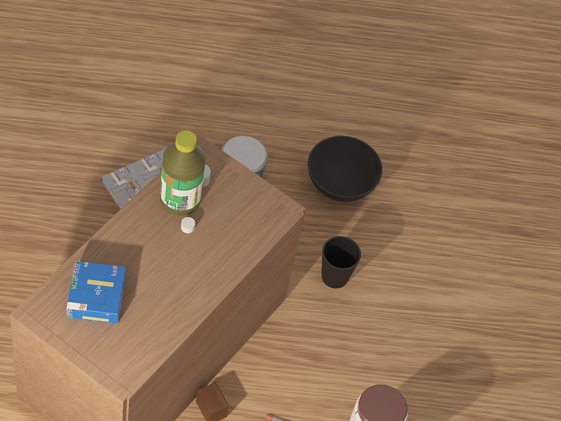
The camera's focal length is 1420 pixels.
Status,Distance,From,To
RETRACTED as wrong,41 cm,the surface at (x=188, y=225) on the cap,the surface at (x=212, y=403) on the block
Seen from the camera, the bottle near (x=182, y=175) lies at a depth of 207 cm.
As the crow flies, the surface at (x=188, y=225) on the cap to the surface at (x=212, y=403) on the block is 30 cm.
